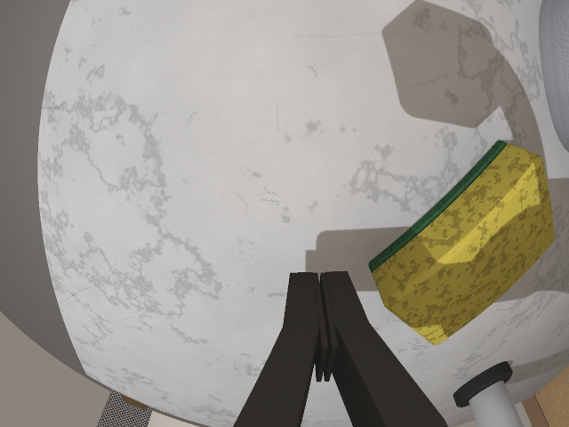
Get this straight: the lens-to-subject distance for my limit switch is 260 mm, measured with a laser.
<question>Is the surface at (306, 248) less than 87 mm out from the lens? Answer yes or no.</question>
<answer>No.</answer>
